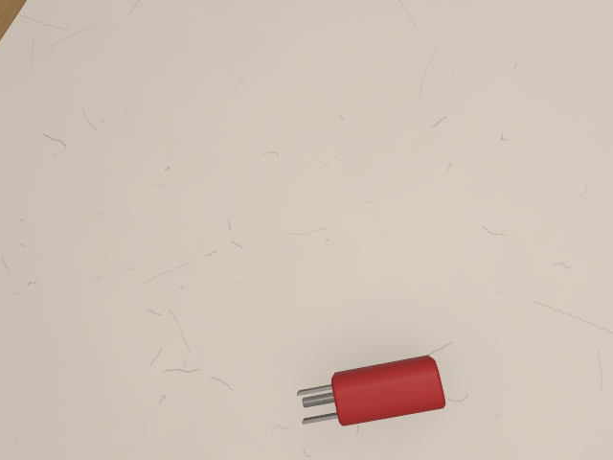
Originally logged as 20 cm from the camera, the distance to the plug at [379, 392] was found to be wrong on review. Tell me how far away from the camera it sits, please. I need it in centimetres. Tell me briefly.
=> Relative to the camera, the plug at [379, 392] sits at a depth of 22.1 cm.
